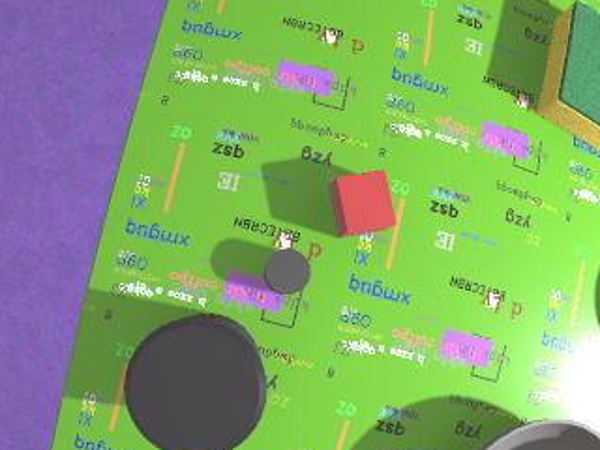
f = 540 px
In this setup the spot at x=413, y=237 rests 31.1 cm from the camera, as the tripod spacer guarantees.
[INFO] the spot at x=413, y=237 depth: 31.1 cm
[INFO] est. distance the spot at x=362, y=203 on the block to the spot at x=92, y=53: 80.6 cm
